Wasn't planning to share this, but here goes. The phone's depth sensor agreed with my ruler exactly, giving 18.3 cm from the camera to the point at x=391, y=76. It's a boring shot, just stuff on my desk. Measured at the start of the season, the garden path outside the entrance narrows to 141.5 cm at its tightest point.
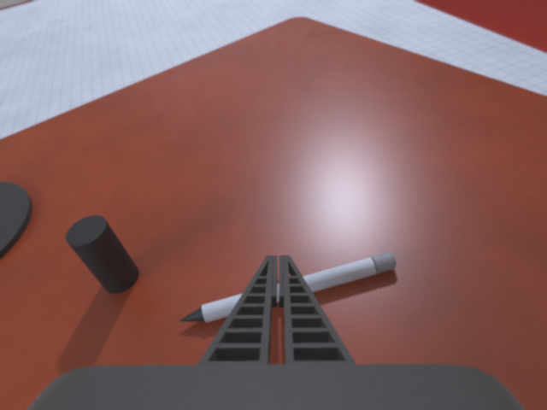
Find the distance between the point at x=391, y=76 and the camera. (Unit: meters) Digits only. 0.183
